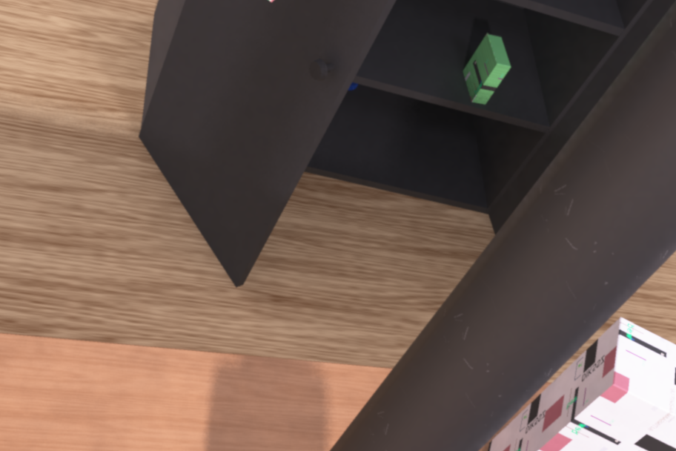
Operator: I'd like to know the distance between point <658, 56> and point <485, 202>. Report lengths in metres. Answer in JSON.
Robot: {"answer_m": 1.671}
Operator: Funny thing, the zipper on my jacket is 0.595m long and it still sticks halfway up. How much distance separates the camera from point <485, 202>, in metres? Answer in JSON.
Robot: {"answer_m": 2}
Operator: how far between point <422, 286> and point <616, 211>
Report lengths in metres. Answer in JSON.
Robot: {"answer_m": 1.471}
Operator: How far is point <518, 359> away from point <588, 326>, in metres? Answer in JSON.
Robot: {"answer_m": 0.032}
